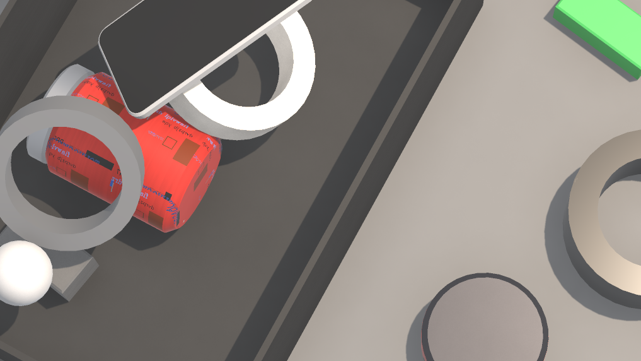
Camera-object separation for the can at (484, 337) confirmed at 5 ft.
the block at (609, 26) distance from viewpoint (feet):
5
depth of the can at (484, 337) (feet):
5
